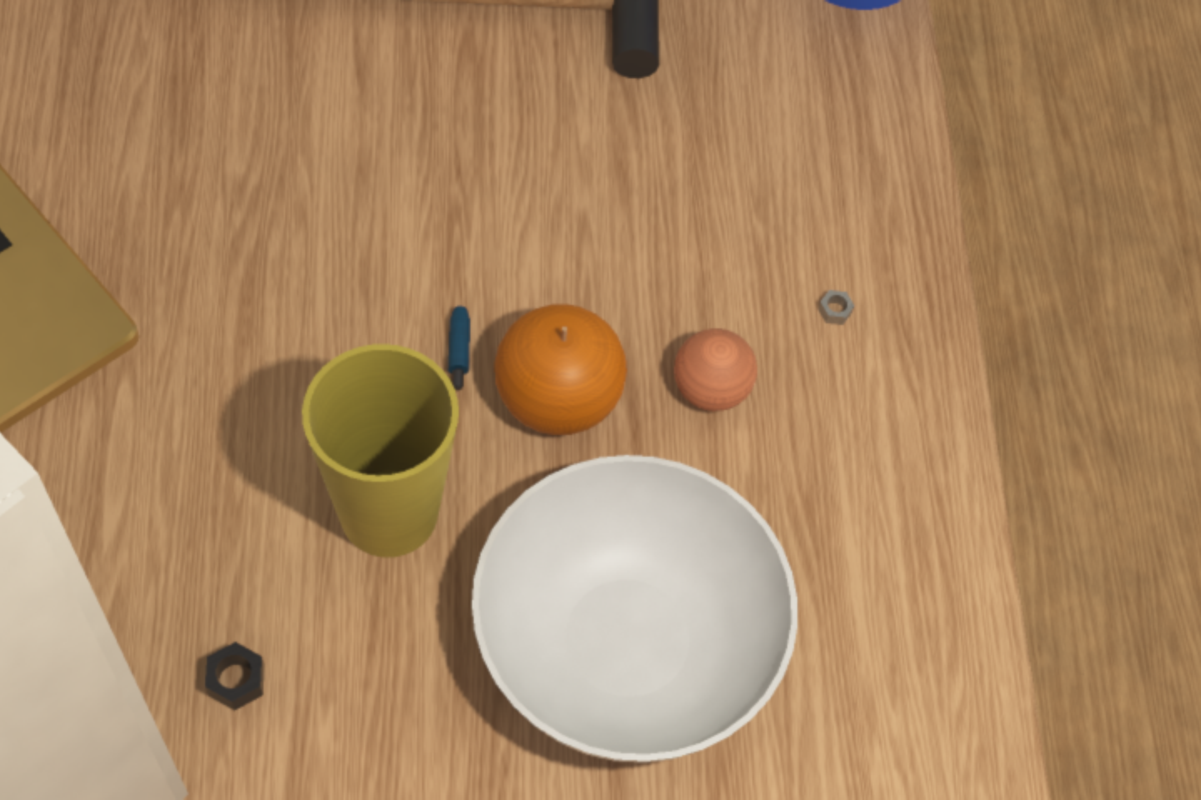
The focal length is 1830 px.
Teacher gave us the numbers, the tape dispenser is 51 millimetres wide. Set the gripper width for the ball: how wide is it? 41 millimetres
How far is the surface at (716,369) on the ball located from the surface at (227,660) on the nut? 278 millimetres
